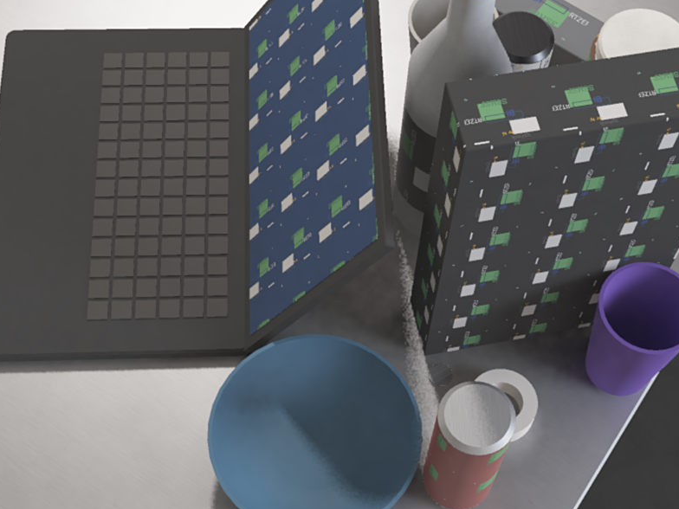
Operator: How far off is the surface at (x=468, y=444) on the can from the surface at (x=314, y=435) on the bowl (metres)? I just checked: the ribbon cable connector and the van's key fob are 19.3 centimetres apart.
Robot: 0.173
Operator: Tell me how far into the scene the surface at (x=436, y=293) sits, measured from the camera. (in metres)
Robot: 0.904
